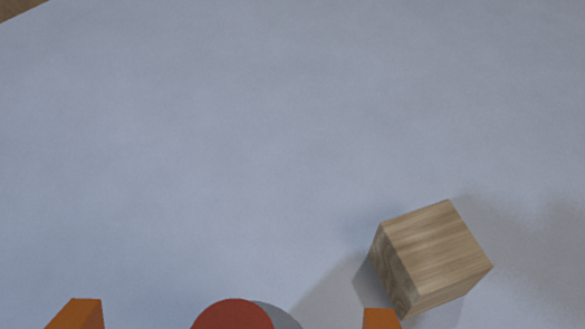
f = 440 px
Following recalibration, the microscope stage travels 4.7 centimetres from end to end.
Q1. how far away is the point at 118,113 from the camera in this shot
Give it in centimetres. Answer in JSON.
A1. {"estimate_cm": 45.3}

